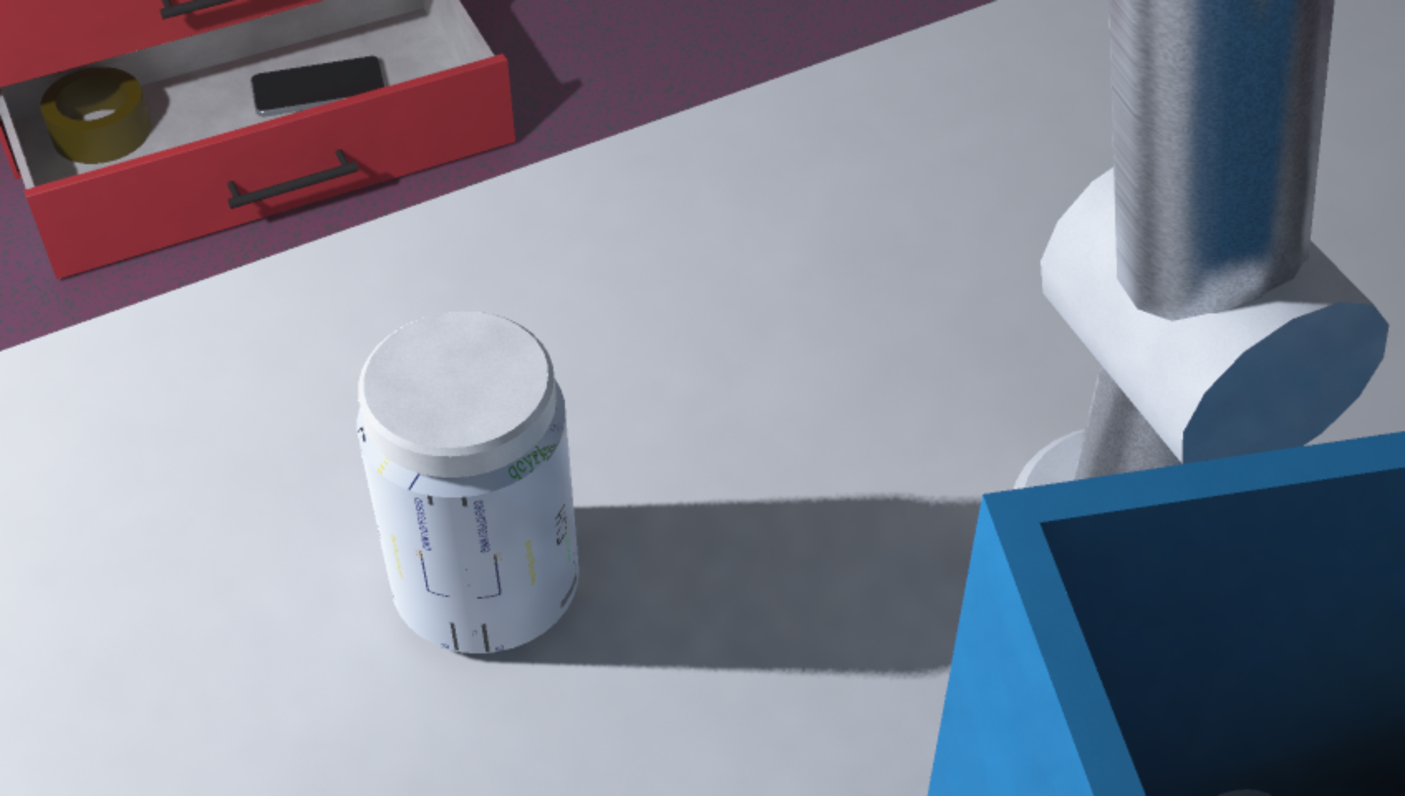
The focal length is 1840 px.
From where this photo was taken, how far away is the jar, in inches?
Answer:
~24.1 in
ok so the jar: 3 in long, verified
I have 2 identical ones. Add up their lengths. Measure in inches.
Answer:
6 in
